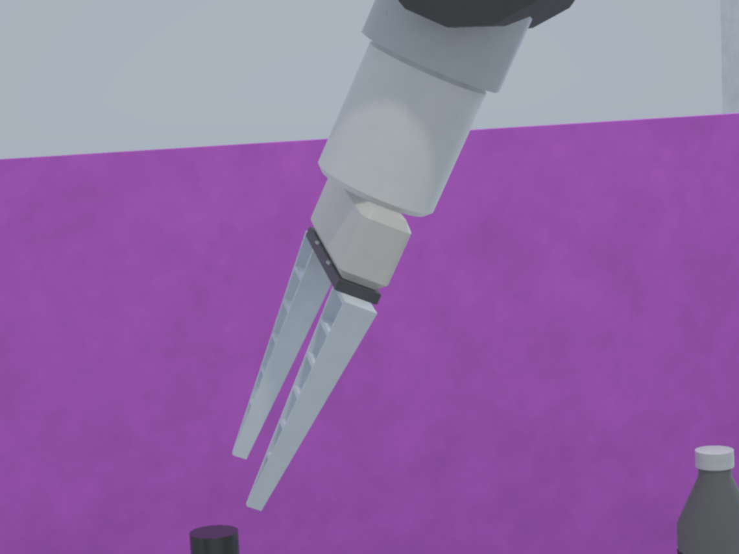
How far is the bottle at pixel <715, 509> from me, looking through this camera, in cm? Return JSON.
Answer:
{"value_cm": 127.3}
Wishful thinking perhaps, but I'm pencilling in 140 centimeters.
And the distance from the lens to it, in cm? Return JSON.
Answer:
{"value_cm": 127.3}
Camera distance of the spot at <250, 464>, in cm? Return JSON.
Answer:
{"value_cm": 148.2}
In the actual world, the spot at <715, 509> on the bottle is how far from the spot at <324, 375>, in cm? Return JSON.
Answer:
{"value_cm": 57.6}
